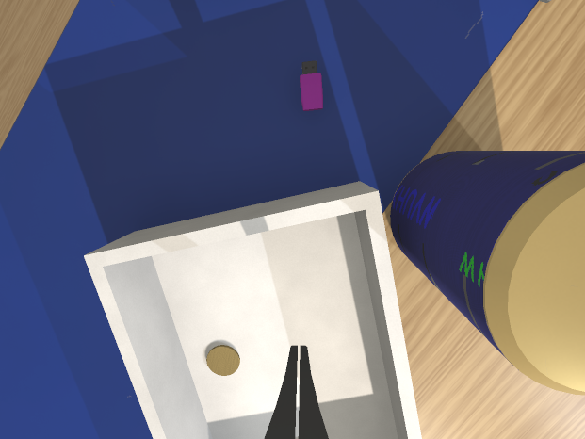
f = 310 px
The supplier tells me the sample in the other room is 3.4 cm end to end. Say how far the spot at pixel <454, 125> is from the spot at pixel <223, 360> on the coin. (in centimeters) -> 20.8
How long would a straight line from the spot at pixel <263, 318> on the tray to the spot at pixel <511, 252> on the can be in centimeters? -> 15.7
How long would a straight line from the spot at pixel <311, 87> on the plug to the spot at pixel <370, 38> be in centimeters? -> 4.3
